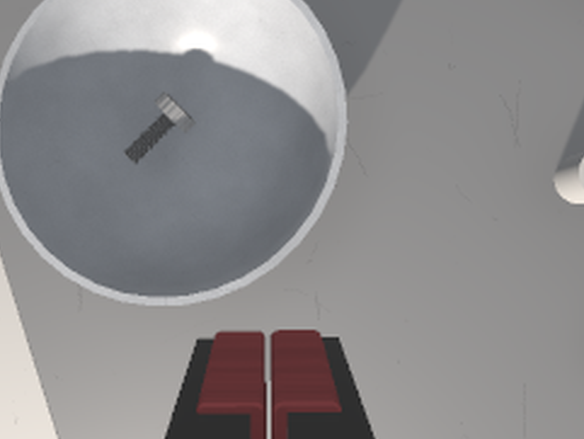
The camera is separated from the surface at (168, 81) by 26.8 cm.
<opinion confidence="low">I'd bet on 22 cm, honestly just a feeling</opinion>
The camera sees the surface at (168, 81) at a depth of 26.8 cm.
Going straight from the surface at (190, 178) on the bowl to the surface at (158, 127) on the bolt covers 2.7 cm.
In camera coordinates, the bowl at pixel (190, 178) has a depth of 26.7 cm.
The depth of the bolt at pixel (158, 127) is 25.6 cm.
